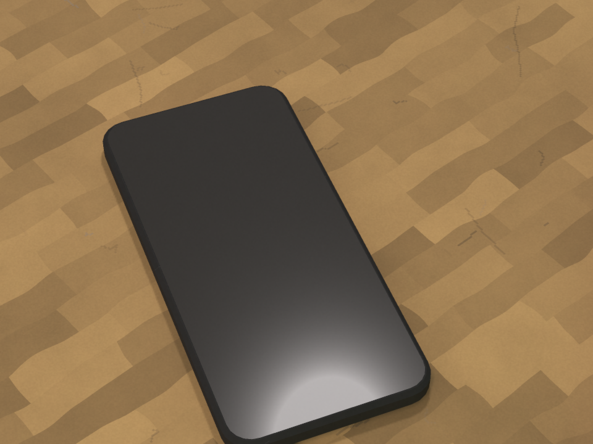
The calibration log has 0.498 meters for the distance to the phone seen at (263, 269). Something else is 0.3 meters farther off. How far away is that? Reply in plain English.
Going by the figure you gave, it's 0.798 meters.
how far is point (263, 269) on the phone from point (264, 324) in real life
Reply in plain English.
It comes to 0.022 meters.
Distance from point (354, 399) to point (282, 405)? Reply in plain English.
0.023 meters
